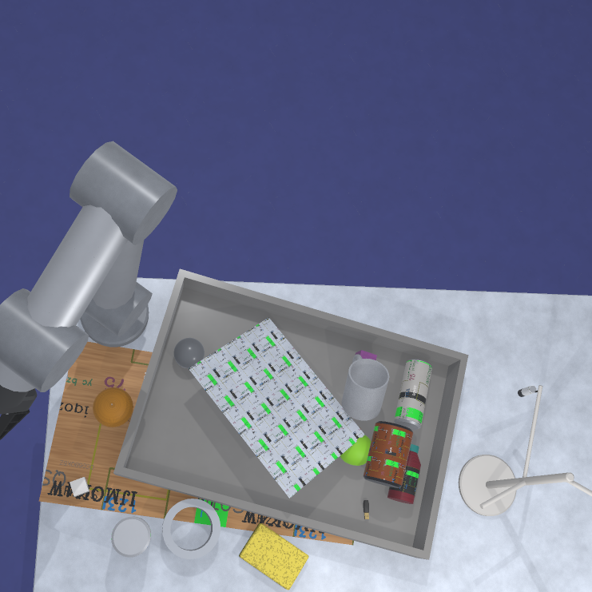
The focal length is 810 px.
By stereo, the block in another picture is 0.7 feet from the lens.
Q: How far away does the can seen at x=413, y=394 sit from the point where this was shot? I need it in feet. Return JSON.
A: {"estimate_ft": 5.2}
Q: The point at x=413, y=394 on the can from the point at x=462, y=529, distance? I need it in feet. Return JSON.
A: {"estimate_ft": 0.9}
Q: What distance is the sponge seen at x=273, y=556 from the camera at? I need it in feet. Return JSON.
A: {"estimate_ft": 5}
